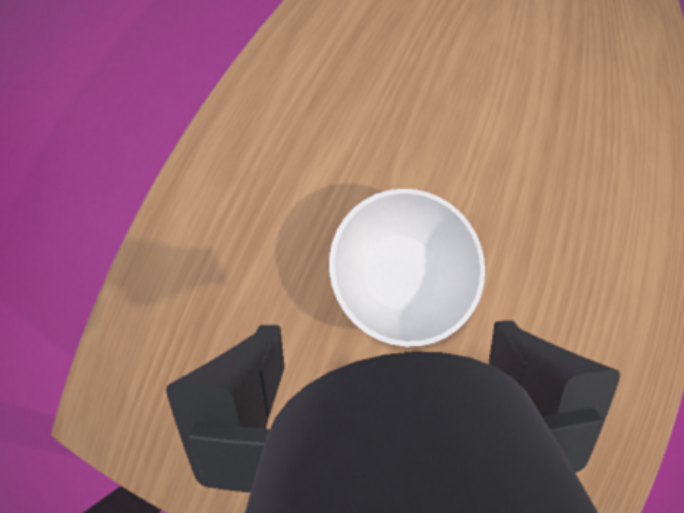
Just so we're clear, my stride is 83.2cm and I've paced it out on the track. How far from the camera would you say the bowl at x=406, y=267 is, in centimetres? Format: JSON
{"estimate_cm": 25.4}
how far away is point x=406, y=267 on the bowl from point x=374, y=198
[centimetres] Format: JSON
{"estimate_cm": 5.3}
